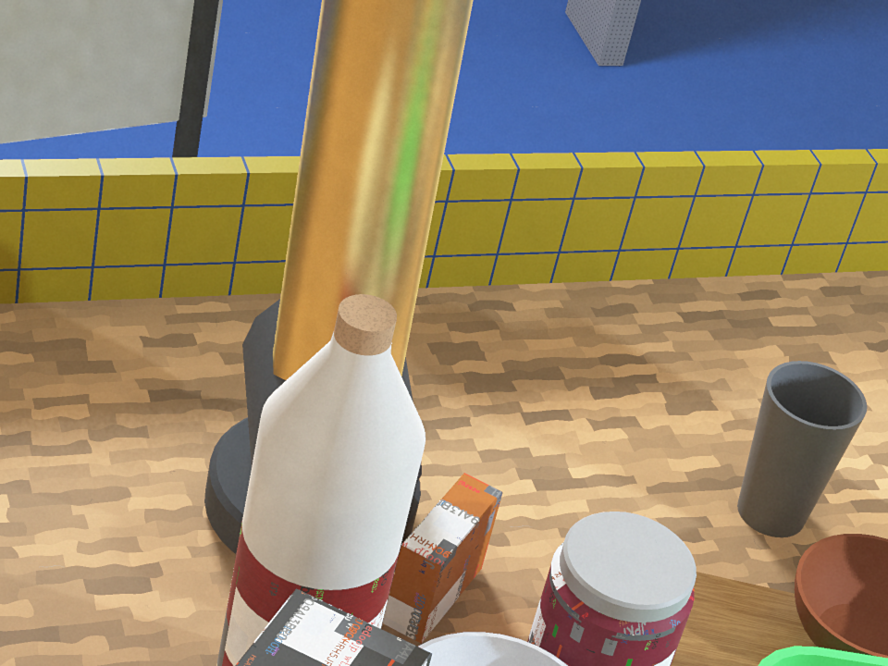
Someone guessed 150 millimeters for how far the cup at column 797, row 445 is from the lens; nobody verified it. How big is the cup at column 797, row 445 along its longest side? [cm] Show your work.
Distance from the camera ≈ 145.9 cm
Opposite edges: (751, 526), (830, 368)
Span in the image = sqrt((830 - 751)^2 + (526 - 368)^2) = 177 px
Focal length ≈ 2090 px
Physical span = distance from the camera * span in the image / focal length = 145.9 * 177 / 2090 = 12.4 cm
